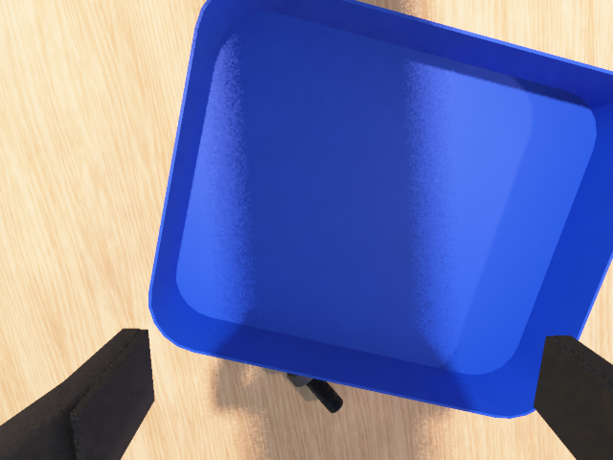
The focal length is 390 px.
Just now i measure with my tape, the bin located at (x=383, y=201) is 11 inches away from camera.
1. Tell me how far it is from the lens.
The depth at the bin located at (x=383, y=201) is 11 inches.
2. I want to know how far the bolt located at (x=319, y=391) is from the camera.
Seen from the camera, the bolt located at (x=319, y=391) lies at a depth of 11.5 inches.
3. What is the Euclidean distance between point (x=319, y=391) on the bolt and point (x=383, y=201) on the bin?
Going straight from point (x=319, y=391) on the bolt to point (x=383, y=201) on the bin covers 5.8 inches.
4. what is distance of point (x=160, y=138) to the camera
The distance from the camera to point (x=160, y=138) is 10.7 inches.
